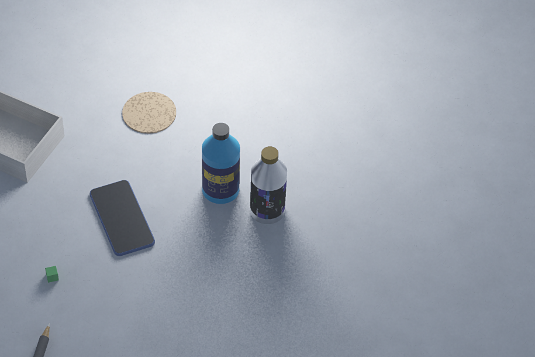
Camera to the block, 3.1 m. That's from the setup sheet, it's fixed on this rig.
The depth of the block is 3.1 m.
